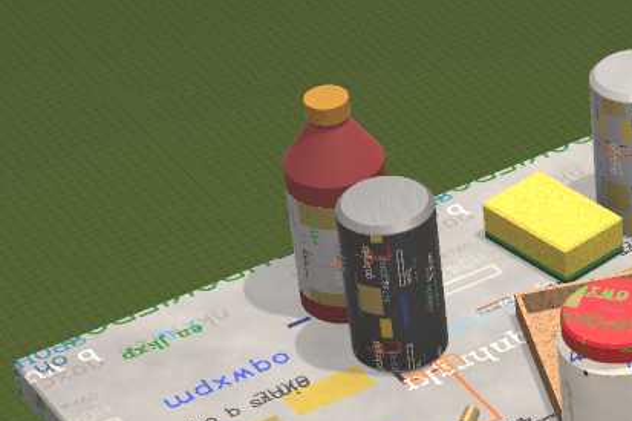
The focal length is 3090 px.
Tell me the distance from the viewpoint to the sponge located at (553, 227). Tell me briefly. The z-distance from the camera to the sponge located at (553, 227) is 2.17 meters.
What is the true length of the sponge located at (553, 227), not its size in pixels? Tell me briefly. The span of the sponge located at (553, 227) along its longest direction is 0.09 meters.
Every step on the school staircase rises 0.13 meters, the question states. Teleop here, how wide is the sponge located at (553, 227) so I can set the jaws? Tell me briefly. The sponge located at (553, 227) has a width of 0.06 meters.
